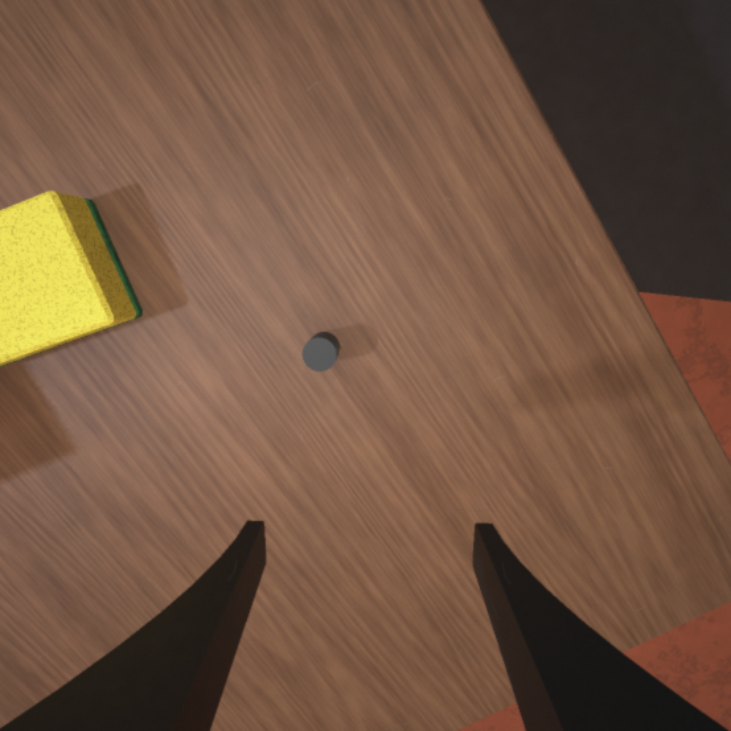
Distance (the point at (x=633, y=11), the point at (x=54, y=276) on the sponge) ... 23in
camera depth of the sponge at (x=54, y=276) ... 8in
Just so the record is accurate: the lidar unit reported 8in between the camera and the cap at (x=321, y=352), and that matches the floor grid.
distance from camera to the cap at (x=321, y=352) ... 8in
